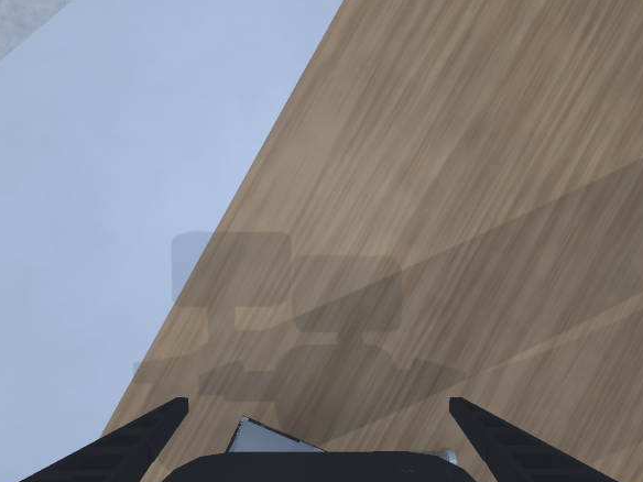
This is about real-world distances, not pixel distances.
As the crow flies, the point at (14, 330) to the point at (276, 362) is 14.9 centimeters.
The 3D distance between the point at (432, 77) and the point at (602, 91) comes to 10.8 centimeters.
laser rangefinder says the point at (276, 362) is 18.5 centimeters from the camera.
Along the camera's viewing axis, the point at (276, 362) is 18.5 centimeters out.
